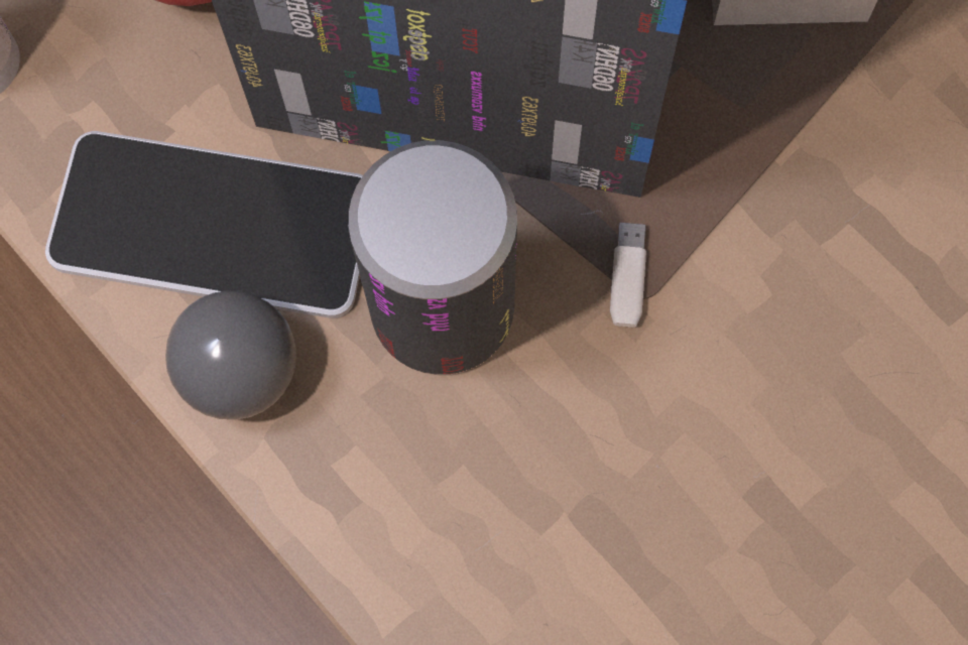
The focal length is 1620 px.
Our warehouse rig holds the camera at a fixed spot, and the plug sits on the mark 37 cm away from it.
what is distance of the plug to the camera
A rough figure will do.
That's 37 cm.
